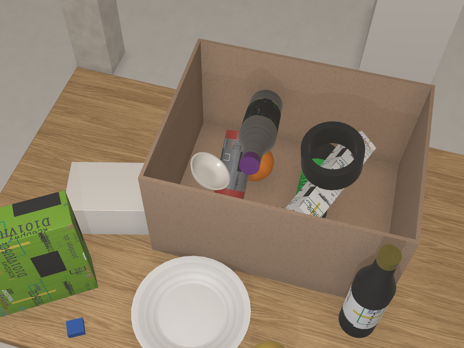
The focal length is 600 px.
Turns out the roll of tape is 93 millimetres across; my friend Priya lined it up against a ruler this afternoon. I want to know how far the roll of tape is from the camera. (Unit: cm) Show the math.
Real span = 9.3 cm (as stated)
Opposite edges: (301, 155), (364, 155)
Span in pixels = 364 - 301 = 63 px
Depth = focal length * real span / span in pixels = 600 * 9.3 / 63 = 88.6 cm
